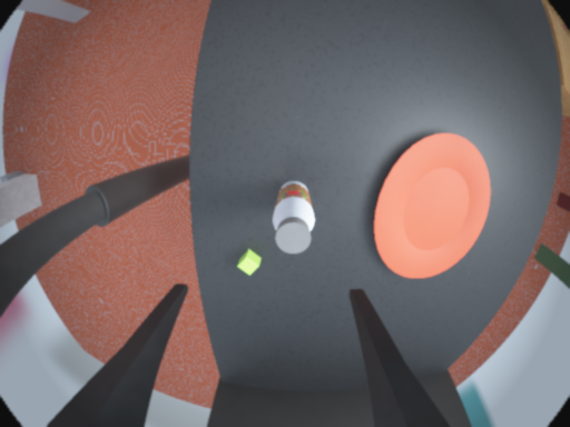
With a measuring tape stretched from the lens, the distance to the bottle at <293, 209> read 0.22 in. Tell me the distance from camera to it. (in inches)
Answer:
That 0.22 in doesn't fit this picture. I'd estimate 7.7 in.
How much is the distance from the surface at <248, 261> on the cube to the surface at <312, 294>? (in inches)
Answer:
About 5.4 in.
